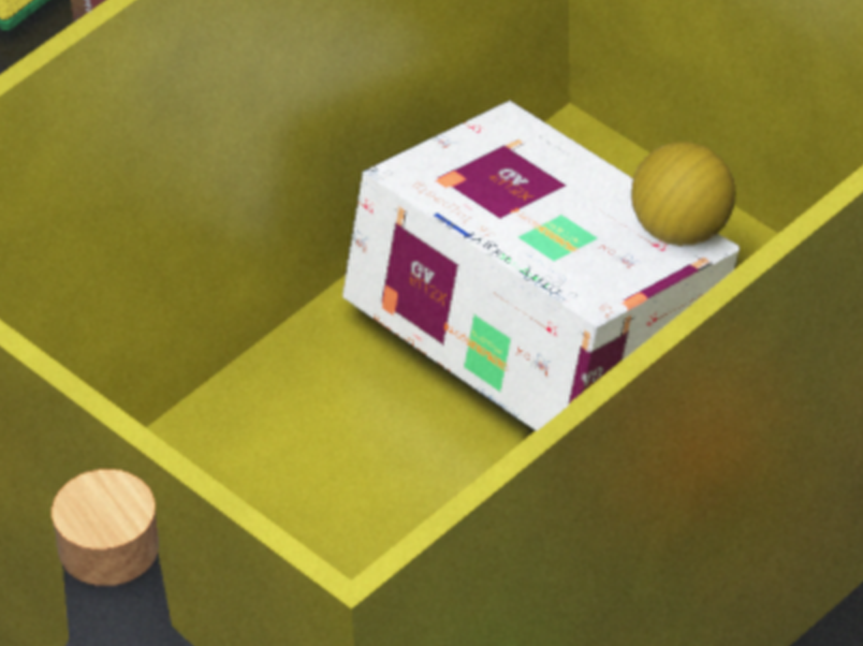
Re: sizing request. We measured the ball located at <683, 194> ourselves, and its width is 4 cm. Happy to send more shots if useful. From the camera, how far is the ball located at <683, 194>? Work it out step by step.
Physical size = 4.0 cm (as stated)
Edges: (636, 171), (728, 217)
Size in pixels = √((728 - 636)² + (217 - 171)²) = 103 px
Focal length ≈ 4110 px
Distance = focal length · physical size / size in pixels = 4110 · 4.0 / 103 = 159.6 cm
